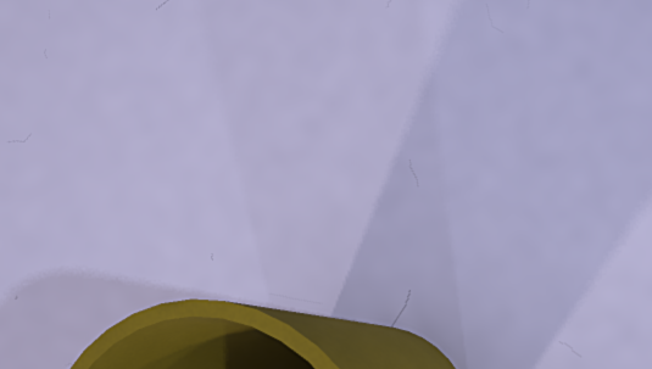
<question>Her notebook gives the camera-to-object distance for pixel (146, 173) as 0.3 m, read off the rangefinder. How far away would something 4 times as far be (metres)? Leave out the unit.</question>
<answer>1.2</answer>
